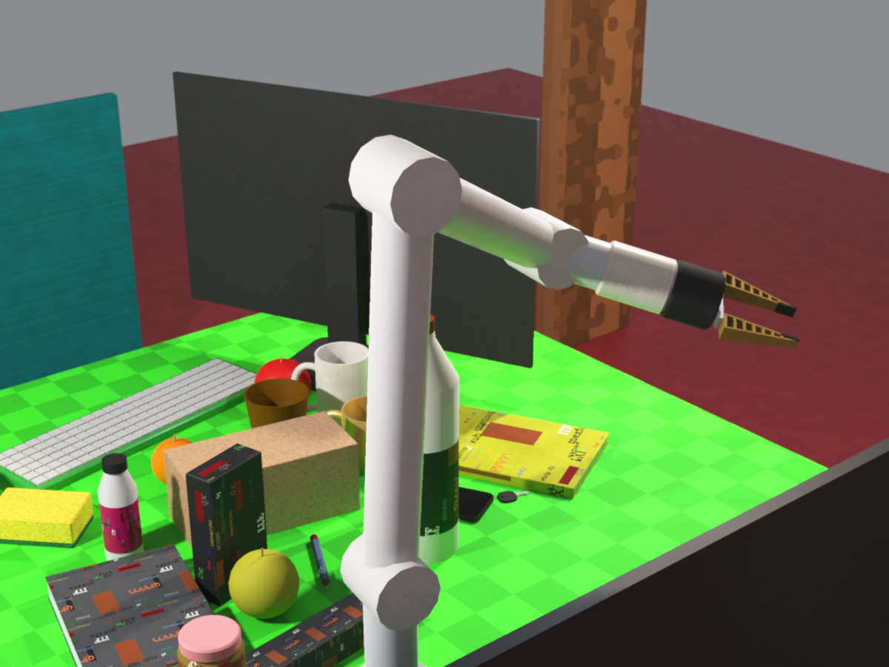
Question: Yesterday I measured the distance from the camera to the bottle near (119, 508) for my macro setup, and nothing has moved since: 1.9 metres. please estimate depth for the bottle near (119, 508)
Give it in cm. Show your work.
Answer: Distance = 190.0 cm (your figure)
There's nothing to calculate: the depth is 190.0 cm.
